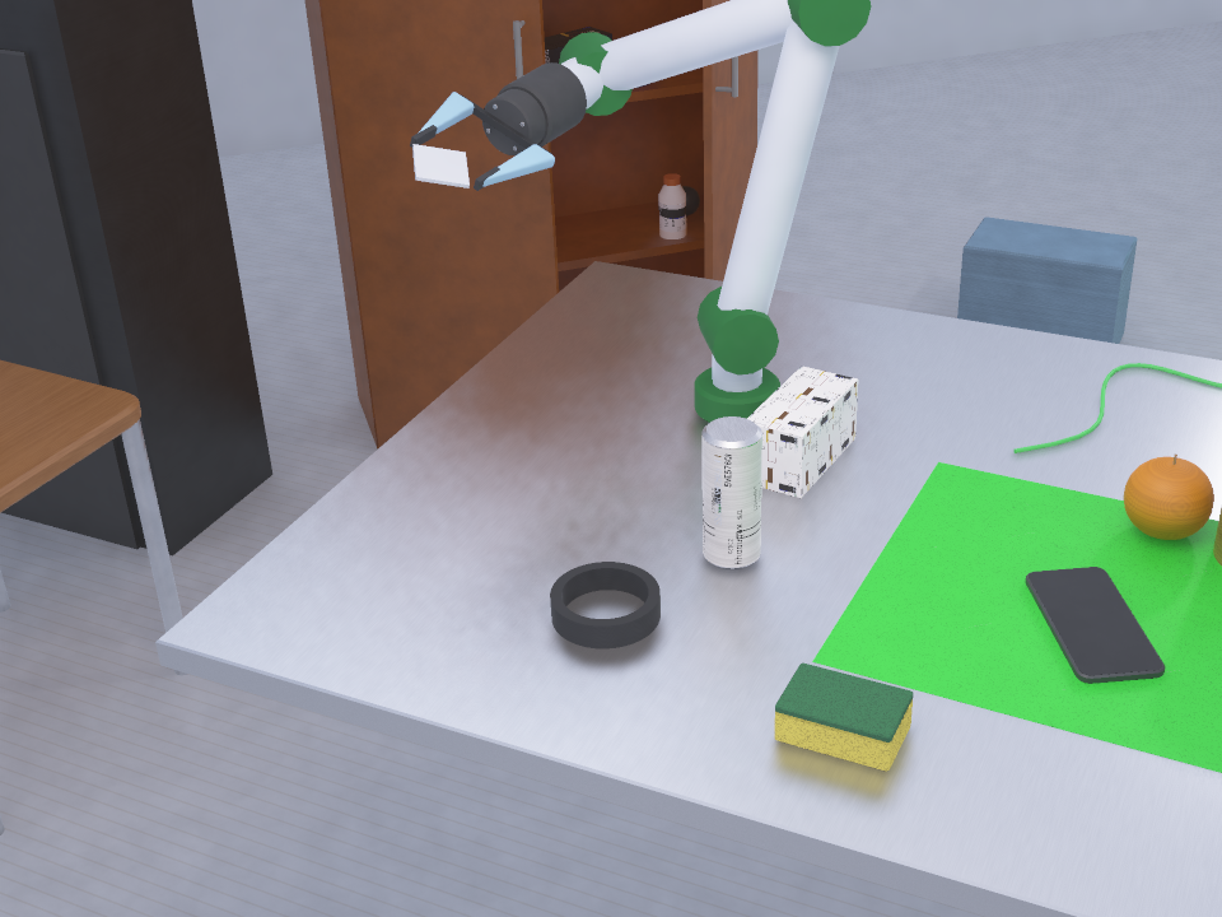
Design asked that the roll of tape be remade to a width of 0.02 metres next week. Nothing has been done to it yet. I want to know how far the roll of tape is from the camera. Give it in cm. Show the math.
Physical size ~ 9.3 cm
Edge pixels: (551, 605), (660, 605)
Size in the image = 660 - 551 = 109 px
Focal length ~ 1590 px
Depth = focal length * physical size / size in the image = 1590 * 9.3 / 109 = 135.7 cm
